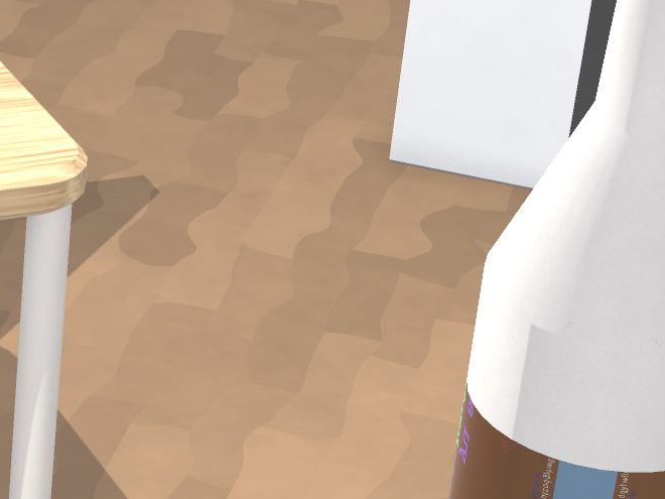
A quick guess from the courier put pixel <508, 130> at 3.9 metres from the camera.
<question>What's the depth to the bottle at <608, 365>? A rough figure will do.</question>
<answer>0.68 metres.</answer>
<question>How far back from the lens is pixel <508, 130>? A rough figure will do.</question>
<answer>2.75 metres.</answer>
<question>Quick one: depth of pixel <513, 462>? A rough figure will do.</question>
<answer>0.7 metres.</answer>
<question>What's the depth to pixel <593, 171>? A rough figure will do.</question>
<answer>0.68 metres.</answer>
